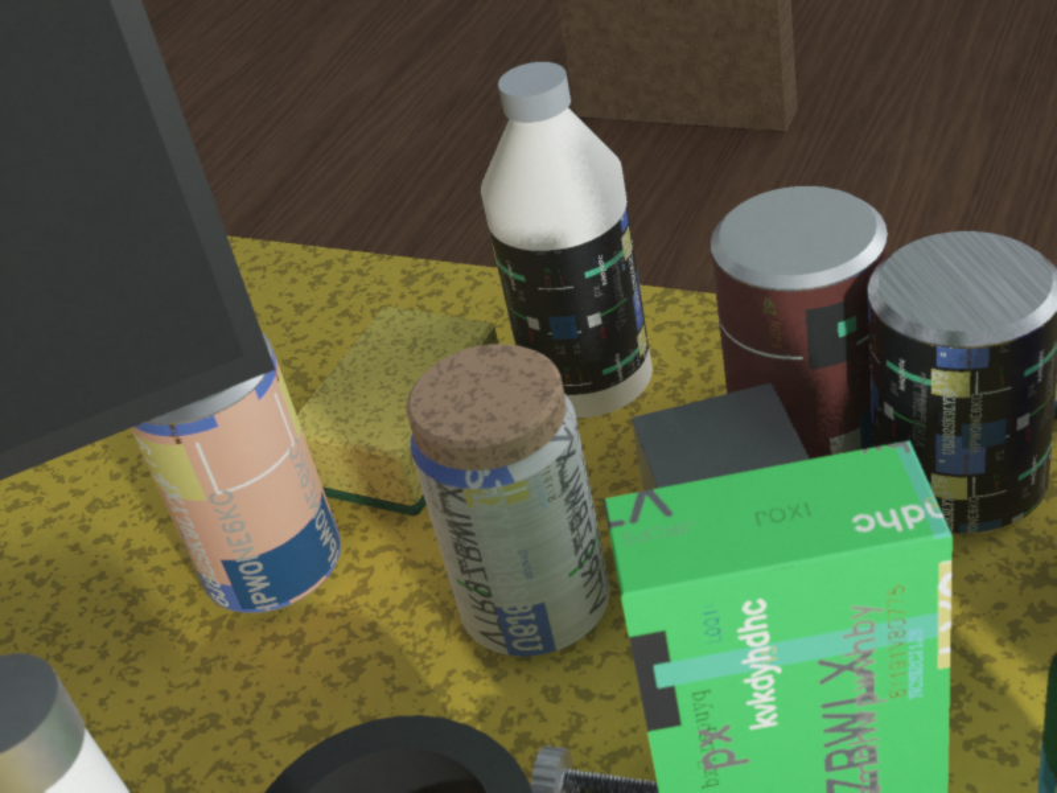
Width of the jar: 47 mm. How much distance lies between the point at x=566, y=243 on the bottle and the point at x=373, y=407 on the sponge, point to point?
about 92 mm

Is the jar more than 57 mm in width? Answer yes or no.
no

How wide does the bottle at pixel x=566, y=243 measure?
about 48 mm

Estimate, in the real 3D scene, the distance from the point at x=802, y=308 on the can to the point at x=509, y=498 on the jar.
about 115 mm

